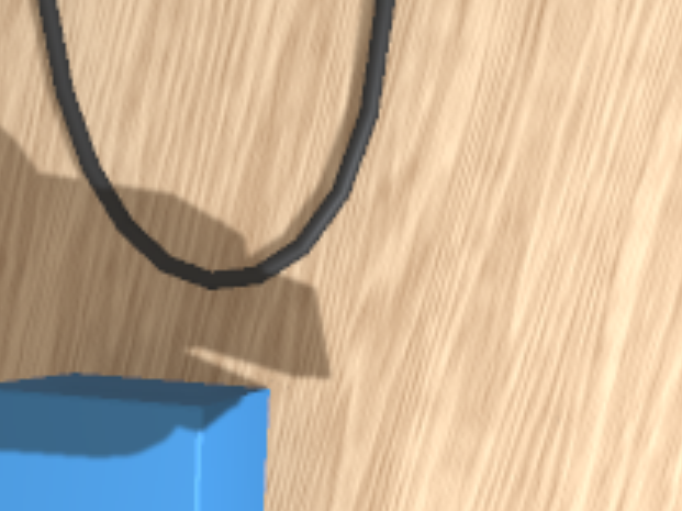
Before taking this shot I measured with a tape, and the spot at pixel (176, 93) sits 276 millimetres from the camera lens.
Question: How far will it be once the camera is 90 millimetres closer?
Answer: That would be 186 millimetres.

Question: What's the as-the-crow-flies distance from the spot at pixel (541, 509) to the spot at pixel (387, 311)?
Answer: 75 millimetres

